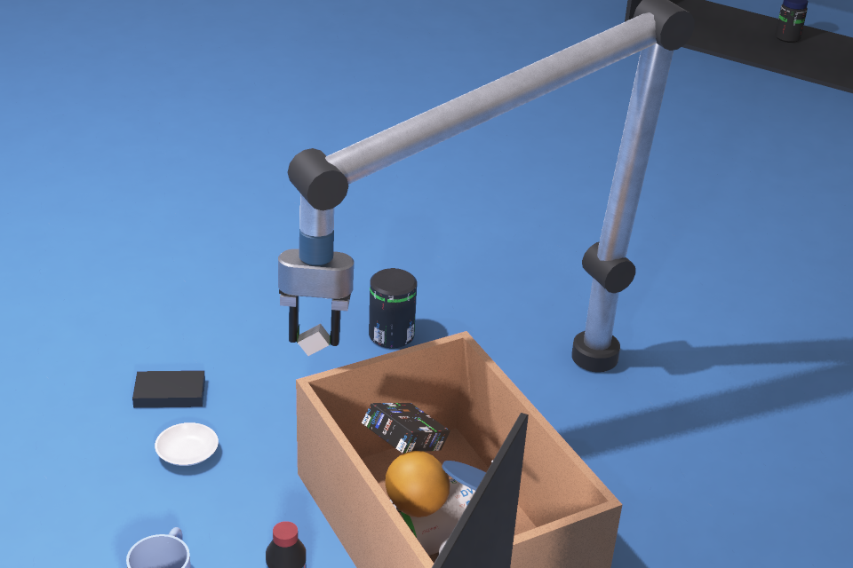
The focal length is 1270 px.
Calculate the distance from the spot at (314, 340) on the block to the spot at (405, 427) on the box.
About 0.2 metres.
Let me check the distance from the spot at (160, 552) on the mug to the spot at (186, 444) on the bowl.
~0.26 metres
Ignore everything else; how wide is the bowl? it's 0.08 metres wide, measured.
I'll go with the given 0.08 metres.
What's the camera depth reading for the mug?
1.45 metres from the camera.
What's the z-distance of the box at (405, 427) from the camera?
The depth is 1.45 metres.
